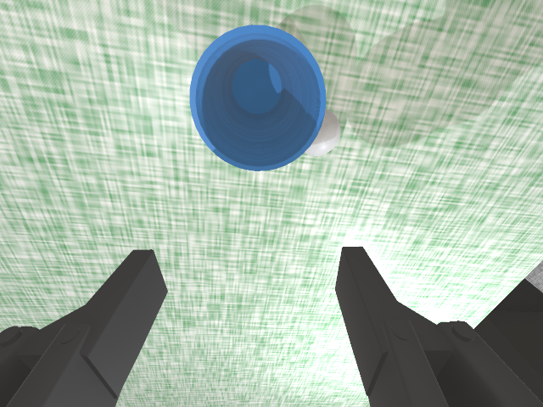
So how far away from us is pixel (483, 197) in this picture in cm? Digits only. 29.5
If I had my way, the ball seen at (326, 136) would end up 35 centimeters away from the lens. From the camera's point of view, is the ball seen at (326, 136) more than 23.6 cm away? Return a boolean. false
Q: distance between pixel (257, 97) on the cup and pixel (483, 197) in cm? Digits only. 30.2
